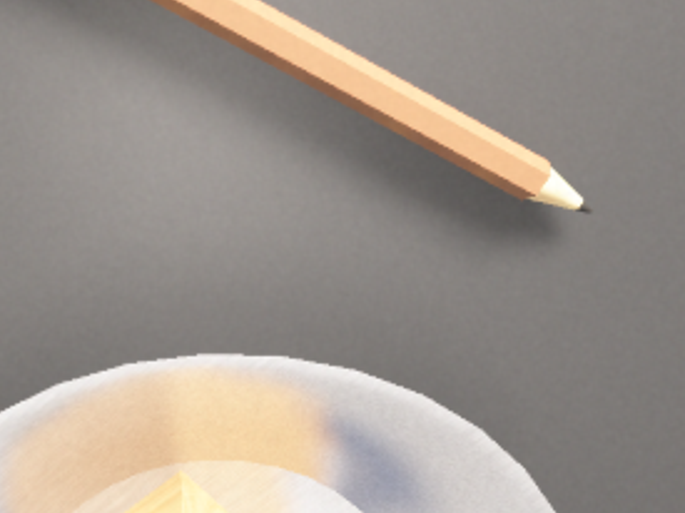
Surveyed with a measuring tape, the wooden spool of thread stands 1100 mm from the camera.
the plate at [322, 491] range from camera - 169 mm
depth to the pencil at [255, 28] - 128 mm
